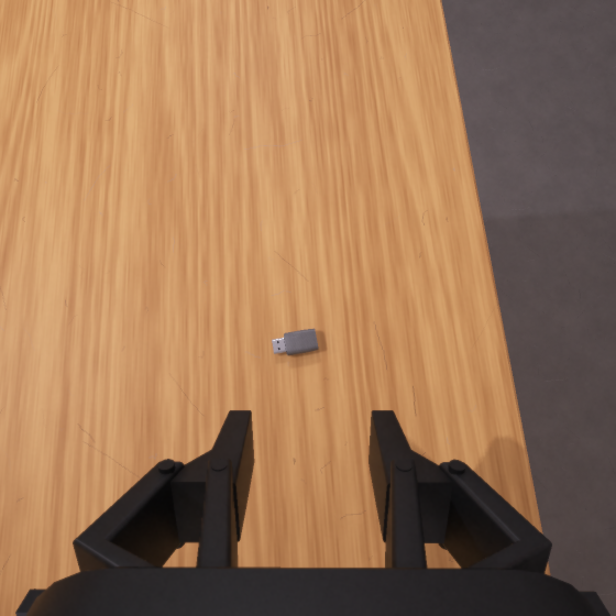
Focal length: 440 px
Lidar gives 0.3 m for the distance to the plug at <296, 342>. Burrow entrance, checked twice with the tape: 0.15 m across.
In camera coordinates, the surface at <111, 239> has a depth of 0.33 m.
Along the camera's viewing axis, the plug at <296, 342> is 0.3 m out.
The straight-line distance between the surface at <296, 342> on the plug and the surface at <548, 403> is 1.01 m.
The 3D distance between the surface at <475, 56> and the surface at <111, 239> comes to 1.42 m.
